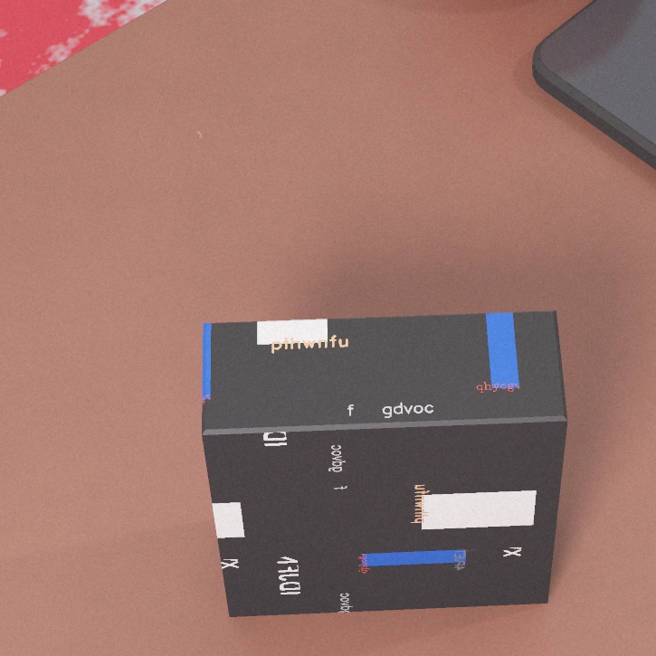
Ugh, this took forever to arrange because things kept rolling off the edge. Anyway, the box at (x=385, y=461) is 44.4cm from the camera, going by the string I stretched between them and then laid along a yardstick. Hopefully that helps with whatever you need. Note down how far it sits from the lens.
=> 44.4cm
